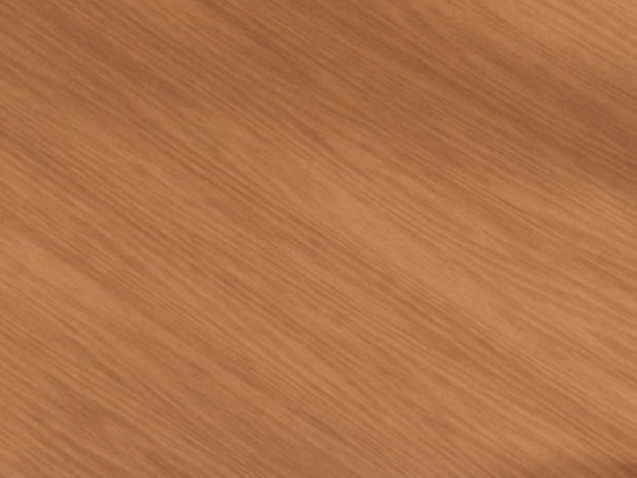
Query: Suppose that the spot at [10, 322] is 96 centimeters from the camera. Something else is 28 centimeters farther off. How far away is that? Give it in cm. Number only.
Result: 124
